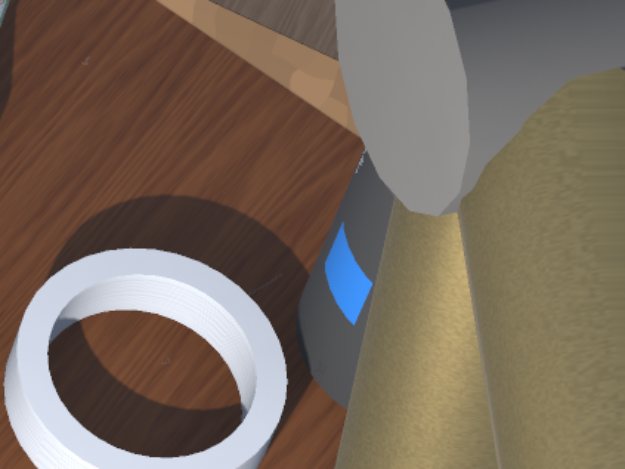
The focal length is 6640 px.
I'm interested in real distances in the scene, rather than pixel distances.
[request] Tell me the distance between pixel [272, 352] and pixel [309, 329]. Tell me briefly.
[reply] Going straight from pixel [272, 352] to pixel [309, 329] covers 2 centimeters.
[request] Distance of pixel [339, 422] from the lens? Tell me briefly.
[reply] The depth of pixel [339, 422] is 239 centimeters.
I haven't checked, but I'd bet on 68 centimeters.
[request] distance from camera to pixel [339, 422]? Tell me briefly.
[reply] Pixel [339, 422] sits 239 centimeters from the camera.
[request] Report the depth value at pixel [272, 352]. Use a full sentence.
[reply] Seen from the camera, pixel [272, 352] lies at a depth of 237 centimeters.
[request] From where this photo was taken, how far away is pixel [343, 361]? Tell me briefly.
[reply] The z-distance from the camera to pixel [343, 361] is 237 centimeters.
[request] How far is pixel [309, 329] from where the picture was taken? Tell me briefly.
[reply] The depth of pixel [309, 329] is 238 centimeters.
